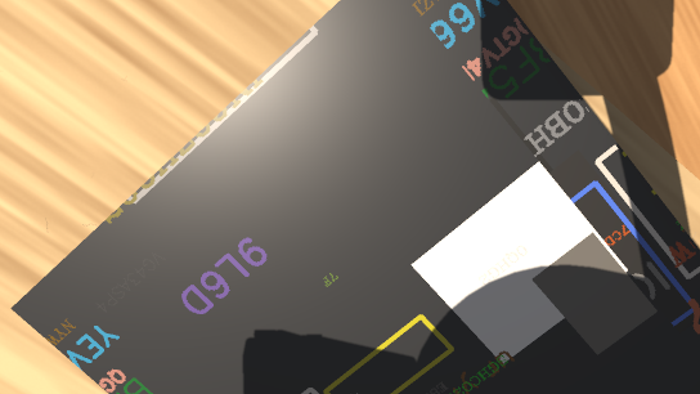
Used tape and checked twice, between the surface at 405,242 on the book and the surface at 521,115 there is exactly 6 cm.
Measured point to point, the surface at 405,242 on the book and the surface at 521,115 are 6 cm apart.
